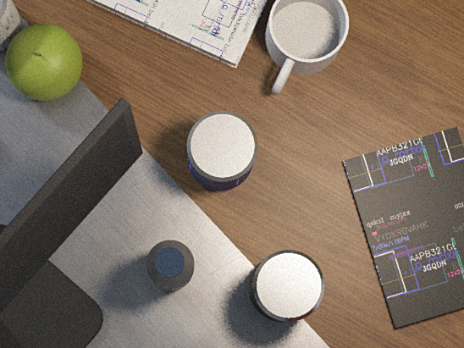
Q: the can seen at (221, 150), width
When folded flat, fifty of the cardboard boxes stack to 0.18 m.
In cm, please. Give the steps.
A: Distance from the camera ≈ 144.0 cm
Edge pixels: (187, 151), (256, 151)
Apparent size = 256 - 187 = 69 px
Focal length ≈ 1390 px
True size = distance from the camera · apparent size / focal length = 144.0 · 69 / 1390 = 7.1 cm
